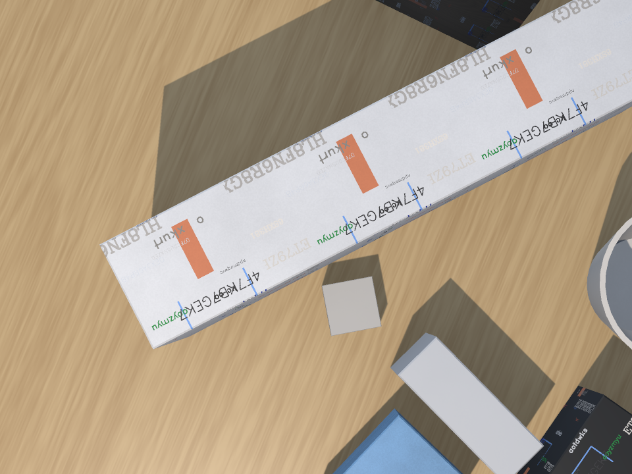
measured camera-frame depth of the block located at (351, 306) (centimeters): 77.8
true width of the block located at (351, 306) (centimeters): 2.9
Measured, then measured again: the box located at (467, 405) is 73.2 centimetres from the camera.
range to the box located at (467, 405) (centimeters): 73.2
